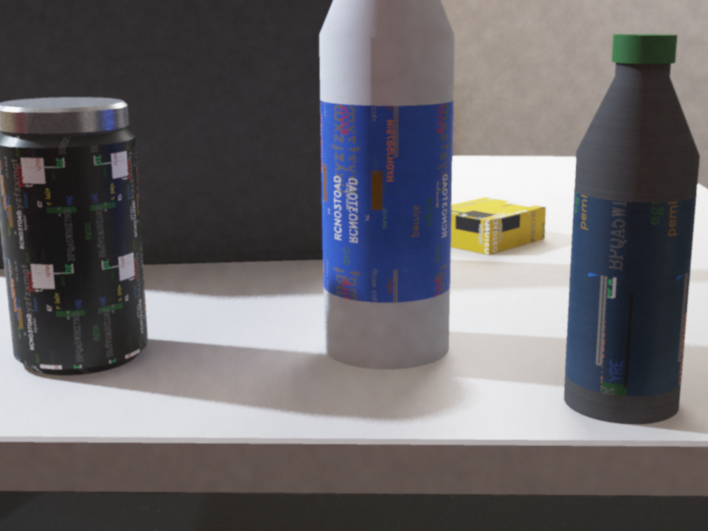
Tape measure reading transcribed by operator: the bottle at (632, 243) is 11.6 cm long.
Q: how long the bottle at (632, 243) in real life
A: 11.6 cm
